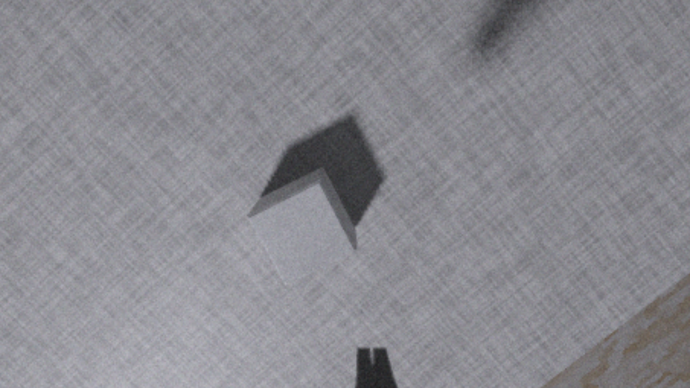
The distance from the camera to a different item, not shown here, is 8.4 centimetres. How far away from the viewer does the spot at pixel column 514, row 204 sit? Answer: It's about 22.5 centimetres away.
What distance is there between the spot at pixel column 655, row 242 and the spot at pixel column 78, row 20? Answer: Just about 25.4 centimetres.
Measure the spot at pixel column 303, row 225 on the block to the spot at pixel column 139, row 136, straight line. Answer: Just about 8.1 centimetres.
